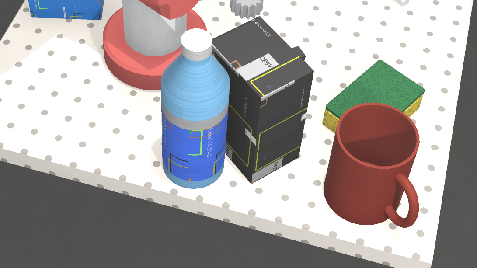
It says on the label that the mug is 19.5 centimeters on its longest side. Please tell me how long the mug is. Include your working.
Physical span ≈ 19.5 cm (from the question)
There's nothing to calculate: the length is 19.5 cm.
